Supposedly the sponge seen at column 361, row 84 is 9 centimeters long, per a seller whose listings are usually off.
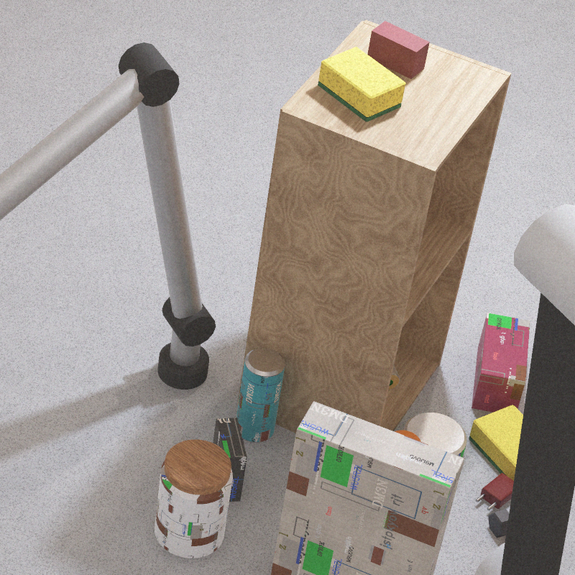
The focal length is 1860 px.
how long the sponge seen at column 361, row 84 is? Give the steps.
Distance from the camera ≈ 223.3 cm
Edge pixels: (328, 58), (395, 109)
Apparent size = √((395 − 328)² + (109 − 58)²) = 84 px
Physical size = distance from the camera × apparent size ÷ focal length = 223.3 × 84 ÷ 1860 = 10.1 cm
